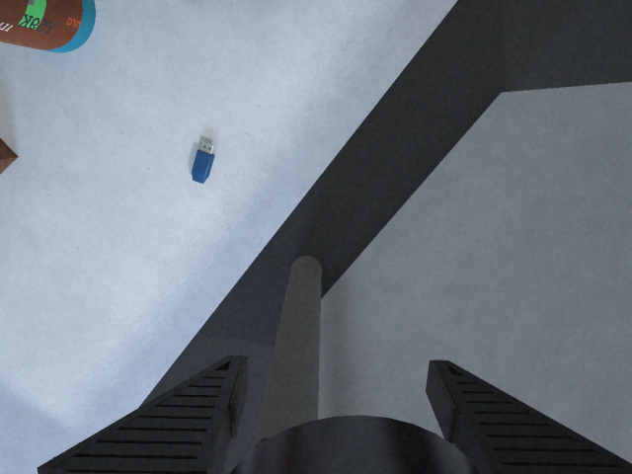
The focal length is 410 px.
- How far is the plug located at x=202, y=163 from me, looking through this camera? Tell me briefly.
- 11.2 inches or so.
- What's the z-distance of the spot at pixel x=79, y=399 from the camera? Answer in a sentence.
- The camera is 14.1 inches from the spot at pixel x=79, y=399.
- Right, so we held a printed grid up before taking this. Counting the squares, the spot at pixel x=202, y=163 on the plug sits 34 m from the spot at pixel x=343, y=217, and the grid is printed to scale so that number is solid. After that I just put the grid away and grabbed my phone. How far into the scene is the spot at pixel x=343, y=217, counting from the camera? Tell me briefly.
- 45.2 inches.
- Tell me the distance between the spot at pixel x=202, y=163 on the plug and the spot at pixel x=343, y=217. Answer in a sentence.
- About 34.5 inches, going by the photo. Is 34 m a typo?
